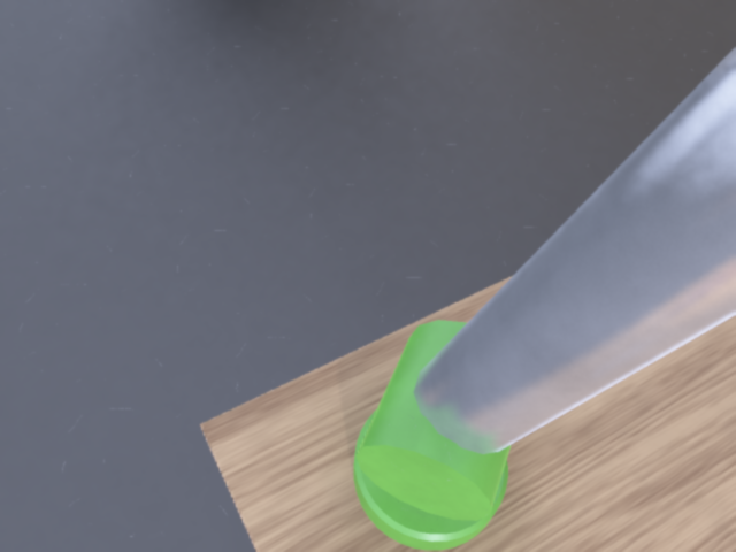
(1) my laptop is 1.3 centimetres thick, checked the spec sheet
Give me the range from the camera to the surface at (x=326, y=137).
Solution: 203.7 centimetres
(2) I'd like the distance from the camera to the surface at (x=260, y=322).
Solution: 160.3 centimetres
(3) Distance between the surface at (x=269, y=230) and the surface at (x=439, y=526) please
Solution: 137.8 centimetres
